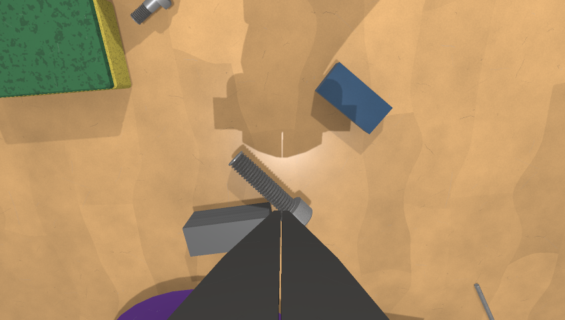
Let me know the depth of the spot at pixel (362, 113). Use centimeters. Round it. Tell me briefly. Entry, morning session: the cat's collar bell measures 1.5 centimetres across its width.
Close to 19 centimetres.
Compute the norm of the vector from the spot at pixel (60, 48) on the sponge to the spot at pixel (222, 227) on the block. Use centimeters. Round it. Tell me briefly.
Close to 16 centimetres.
